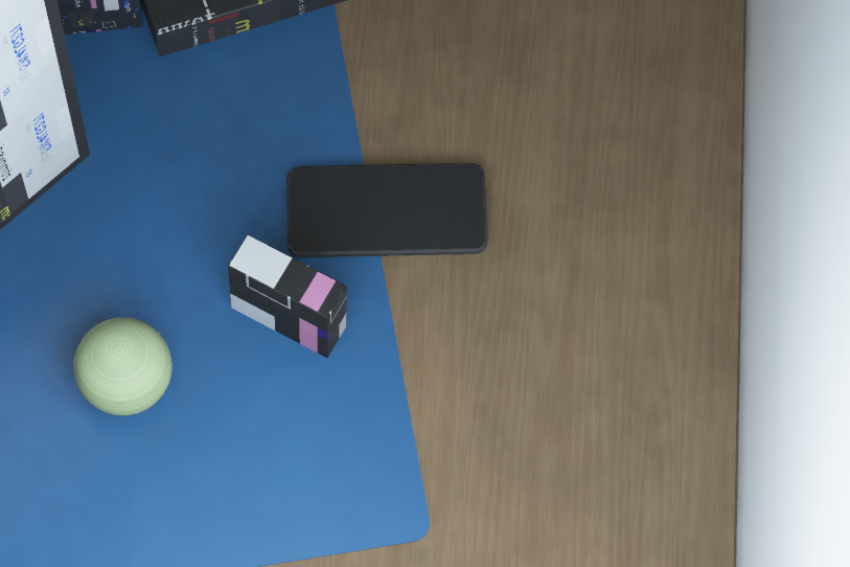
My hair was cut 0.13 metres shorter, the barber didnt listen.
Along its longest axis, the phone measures 0.14 metres.
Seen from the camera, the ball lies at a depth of 1.63 metres.
